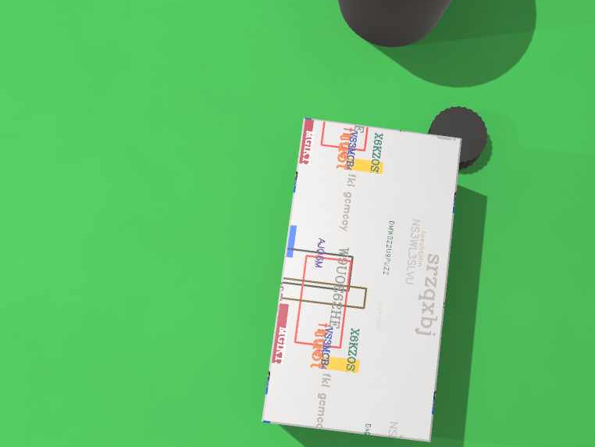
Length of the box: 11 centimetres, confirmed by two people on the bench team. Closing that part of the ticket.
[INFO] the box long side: 11 centimetres
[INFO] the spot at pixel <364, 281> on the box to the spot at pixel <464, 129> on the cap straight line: 9.7 centimetres
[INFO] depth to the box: 32 centimetres
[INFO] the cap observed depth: 38.2 centimetres
